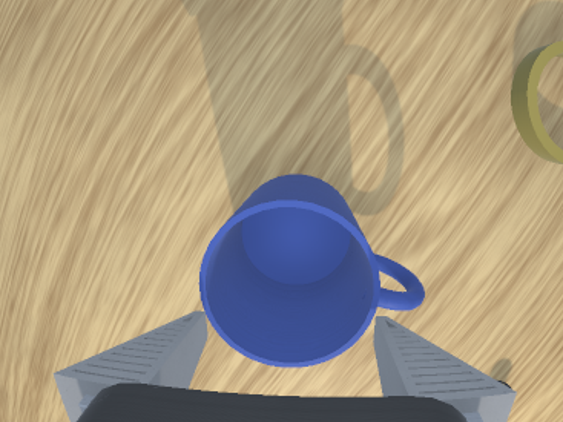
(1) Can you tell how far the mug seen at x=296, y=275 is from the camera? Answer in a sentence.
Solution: The depth is 276 mm.
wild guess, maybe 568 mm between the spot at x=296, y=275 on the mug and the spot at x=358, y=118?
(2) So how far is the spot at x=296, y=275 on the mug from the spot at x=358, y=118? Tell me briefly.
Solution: Roughly 117 mm.
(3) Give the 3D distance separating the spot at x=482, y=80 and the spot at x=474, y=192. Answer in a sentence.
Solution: My estimate is 82 mm.
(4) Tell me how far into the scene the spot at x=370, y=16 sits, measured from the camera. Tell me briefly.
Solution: 241 mm, roughly.
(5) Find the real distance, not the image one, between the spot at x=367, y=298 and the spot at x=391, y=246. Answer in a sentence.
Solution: The distance is about 100 mm.
